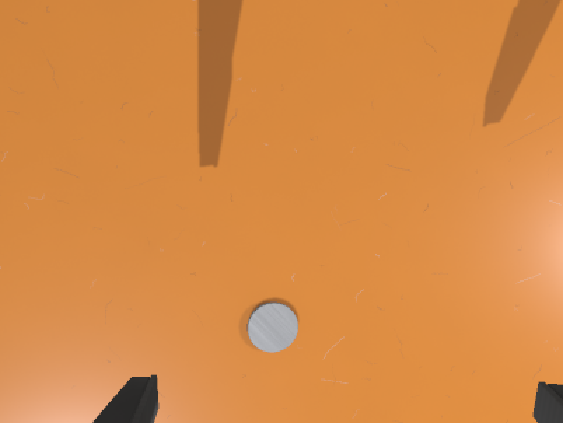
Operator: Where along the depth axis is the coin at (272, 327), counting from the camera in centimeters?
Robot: 20.6 cm
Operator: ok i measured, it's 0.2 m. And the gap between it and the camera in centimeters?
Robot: 20 cm
